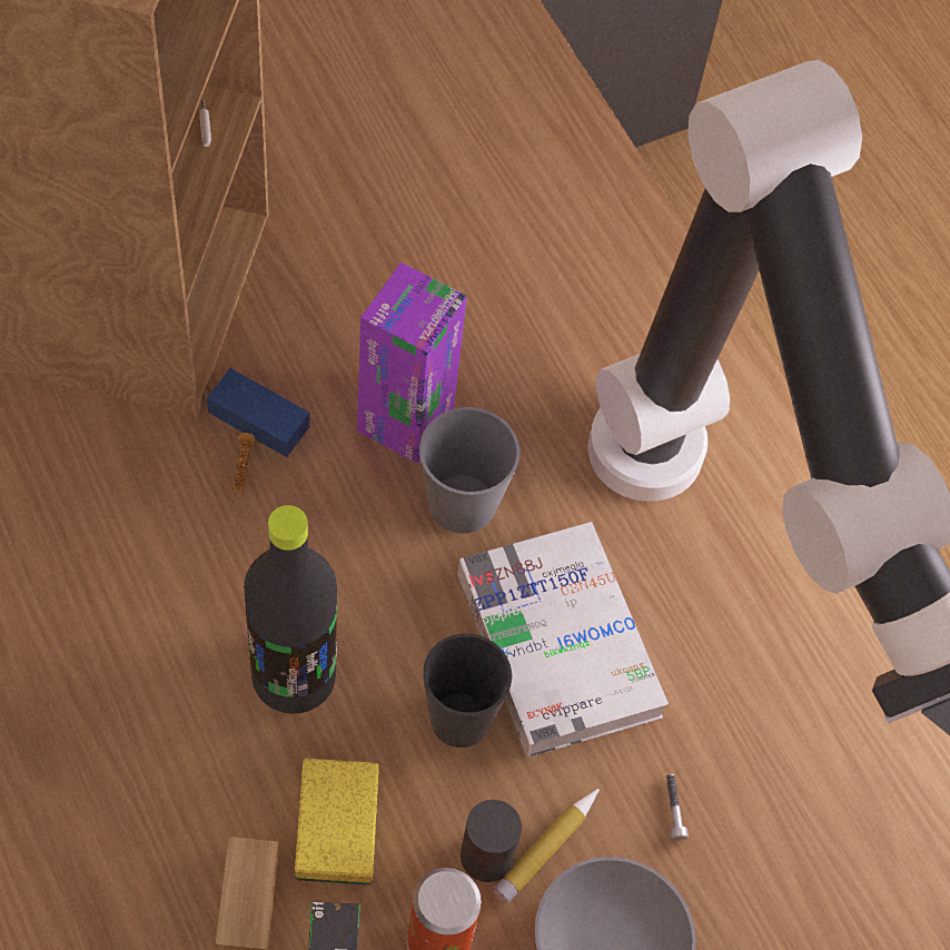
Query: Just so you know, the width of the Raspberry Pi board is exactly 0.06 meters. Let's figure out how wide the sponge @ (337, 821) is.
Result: 0.07 meters.
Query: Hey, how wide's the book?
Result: 0.12 meters.
